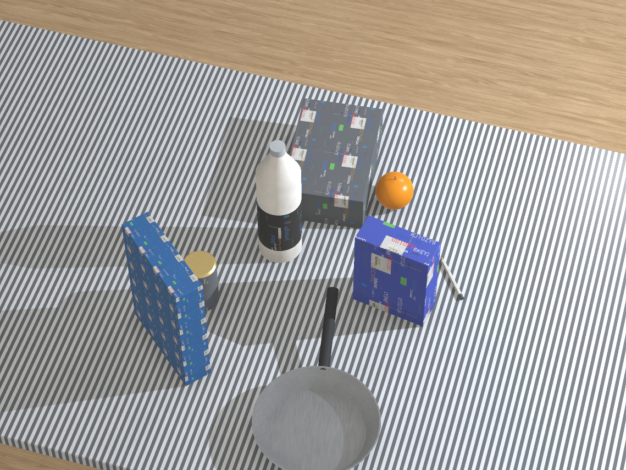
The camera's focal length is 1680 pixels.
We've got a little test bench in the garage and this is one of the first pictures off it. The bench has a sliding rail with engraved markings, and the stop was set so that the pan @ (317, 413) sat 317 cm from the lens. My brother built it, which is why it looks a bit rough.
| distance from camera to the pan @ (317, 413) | 317 cm |
